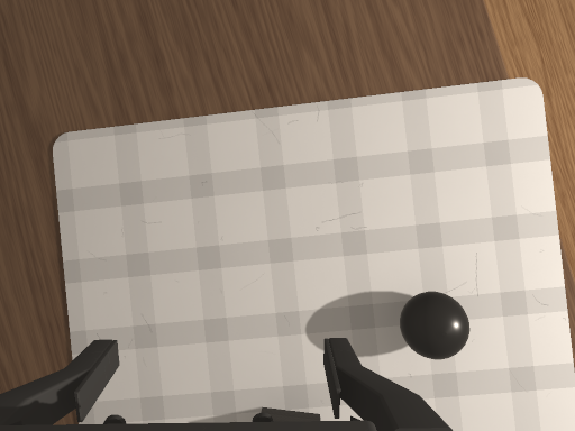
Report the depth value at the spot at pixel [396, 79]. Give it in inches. 9.4 inches from the camera.
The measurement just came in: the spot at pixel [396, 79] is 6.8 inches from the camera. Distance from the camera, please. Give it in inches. 6.8 inches, as you mentioned.
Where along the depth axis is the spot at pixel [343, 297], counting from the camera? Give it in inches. 6.8 inches from the camera.
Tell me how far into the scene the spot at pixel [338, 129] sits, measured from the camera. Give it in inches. That's 6.8 inches.
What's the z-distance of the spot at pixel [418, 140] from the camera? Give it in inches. Depth: 6.7 inches.
